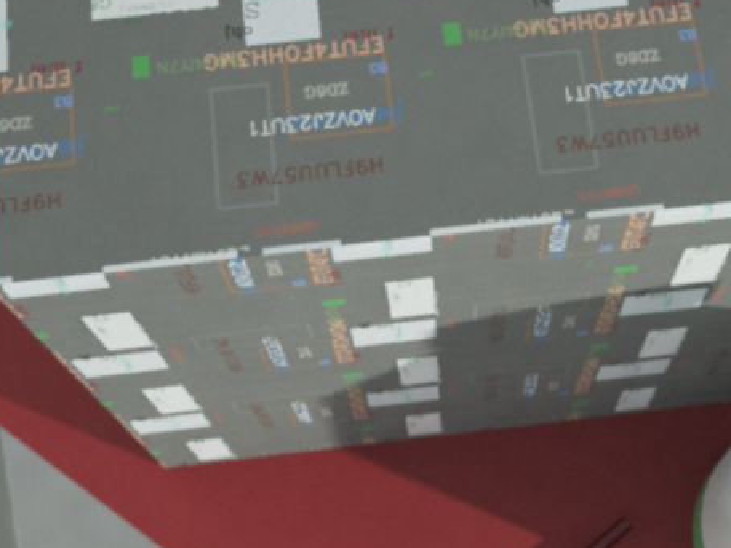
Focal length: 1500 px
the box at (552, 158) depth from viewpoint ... 26.1 cm.
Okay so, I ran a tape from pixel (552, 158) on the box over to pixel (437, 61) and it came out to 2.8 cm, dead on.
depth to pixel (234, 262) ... 26.1 cm.
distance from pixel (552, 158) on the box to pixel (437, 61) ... 2.8 cm.
